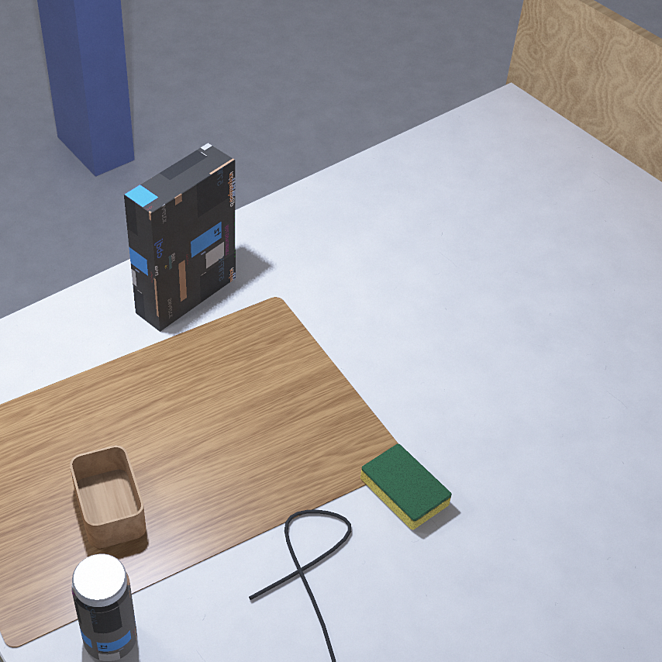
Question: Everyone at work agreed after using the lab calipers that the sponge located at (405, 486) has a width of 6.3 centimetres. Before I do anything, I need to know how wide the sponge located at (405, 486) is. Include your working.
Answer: True size = 6.3 cm (given)
There's nothing to calculate: the width is 6.3 cm.
